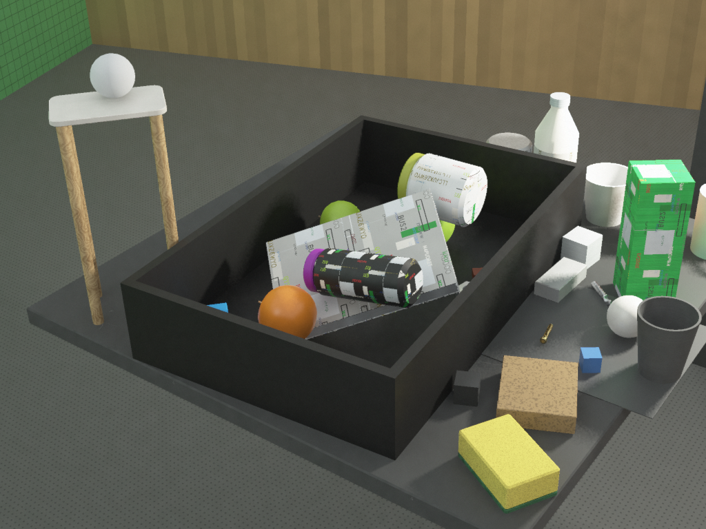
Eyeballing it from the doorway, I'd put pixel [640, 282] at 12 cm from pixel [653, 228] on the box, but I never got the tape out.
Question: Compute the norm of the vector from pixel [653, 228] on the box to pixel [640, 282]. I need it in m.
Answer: around 0.09 metres

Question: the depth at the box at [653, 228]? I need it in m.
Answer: around 1.37 metres

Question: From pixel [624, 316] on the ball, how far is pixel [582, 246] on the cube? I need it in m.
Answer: around 0.19 metres

